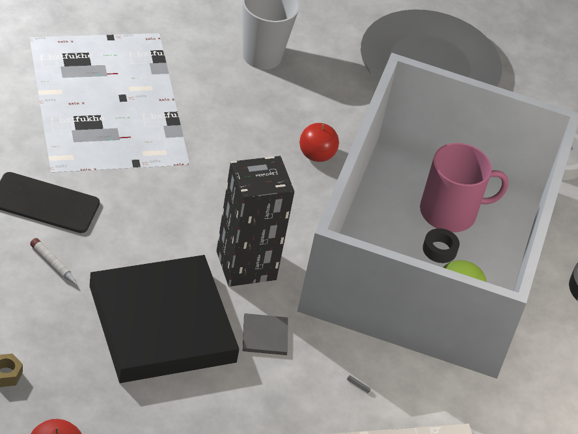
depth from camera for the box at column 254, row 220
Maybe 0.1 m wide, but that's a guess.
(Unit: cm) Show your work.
Actual size ≈ 9.5 cm
Endpoints: (222, 216), (287, 226)
Size in the image = √((287 − 222)² + (226 − 216)²) = 66 px
Focal length ≈ 1640 px
Distance from the camera = focal length × actual size / size in the image = 1640 × 9.5 / 66 = 236.1 cm
